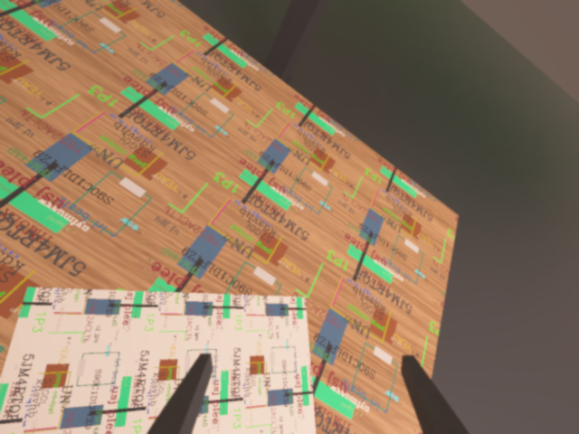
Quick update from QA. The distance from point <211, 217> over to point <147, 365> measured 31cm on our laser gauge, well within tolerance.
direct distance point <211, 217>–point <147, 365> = 31cm
